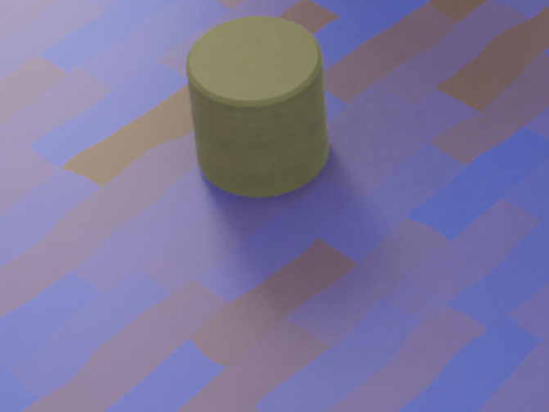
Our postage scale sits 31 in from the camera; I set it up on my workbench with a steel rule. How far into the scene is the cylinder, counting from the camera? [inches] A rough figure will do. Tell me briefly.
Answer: Somewhere near 19 in.
